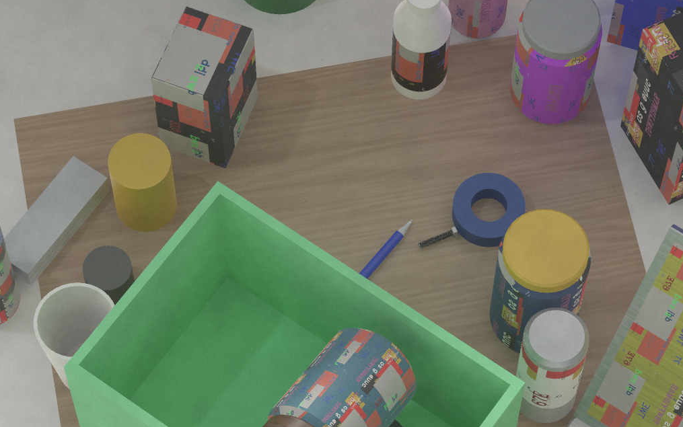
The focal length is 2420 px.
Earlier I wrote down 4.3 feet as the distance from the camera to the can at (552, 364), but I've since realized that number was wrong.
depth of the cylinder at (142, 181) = 6.7 feet
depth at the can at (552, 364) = 6.4 feet
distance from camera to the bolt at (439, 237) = 7 feet
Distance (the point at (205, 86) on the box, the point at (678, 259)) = 1.4 feet
